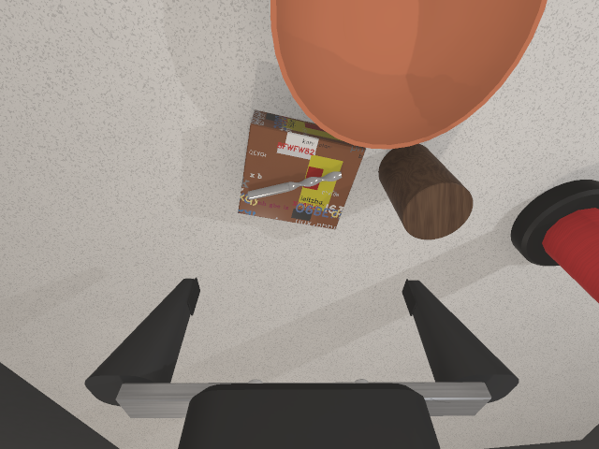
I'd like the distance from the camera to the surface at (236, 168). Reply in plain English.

252 mm, roughly.

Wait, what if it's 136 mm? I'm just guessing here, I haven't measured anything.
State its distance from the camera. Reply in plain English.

Looks like 252 mm.

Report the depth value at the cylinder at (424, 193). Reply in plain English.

Roughly 192 mm.

